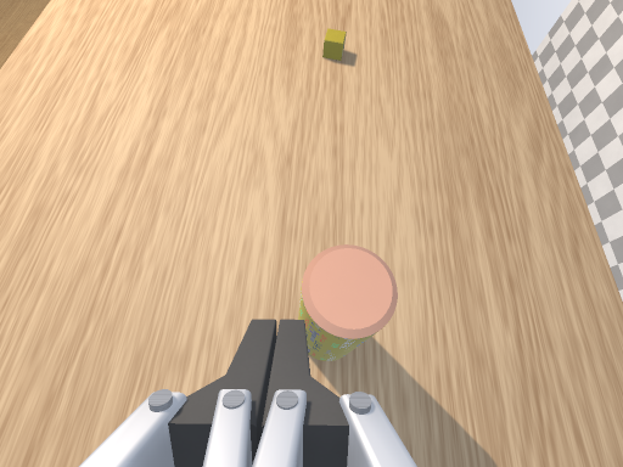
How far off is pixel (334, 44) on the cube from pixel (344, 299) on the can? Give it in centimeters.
39.7
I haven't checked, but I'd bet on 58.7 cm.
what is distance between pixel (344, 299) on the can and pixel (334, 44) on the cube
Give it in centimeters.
39.7
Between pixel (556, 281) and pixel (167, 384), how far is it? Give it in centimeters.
37.9
